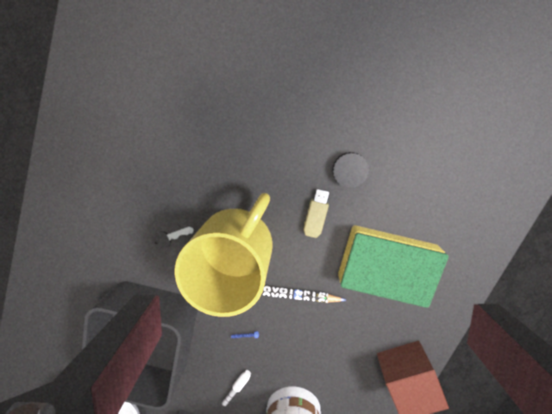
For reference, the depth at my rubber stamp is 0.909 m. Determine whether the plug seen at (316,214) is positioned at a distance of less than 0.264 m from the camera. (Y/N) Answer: N.
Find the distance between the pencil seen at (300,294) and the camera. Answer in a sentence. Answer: The camera sees the pencil seen at (300,294) at a depth of 0.389 m.
